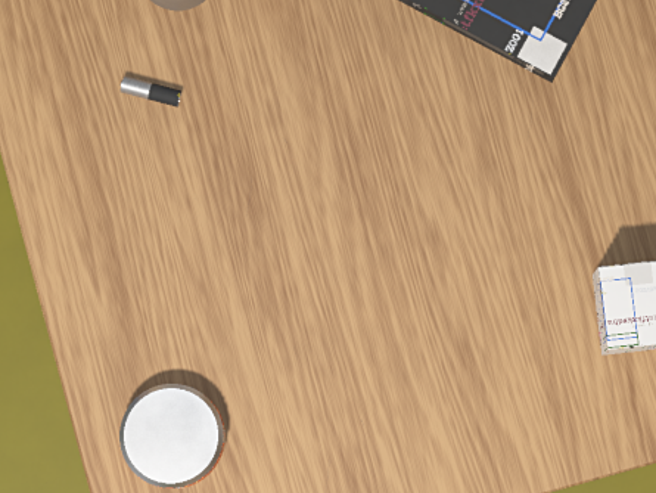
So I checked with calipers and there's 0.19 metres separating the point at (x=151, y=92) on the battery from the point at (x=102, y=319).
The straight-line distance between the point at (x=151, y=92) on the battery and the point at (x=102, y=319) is 0.19 metres.
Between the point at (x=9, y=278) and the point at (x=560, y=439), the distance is 0.91 metres.
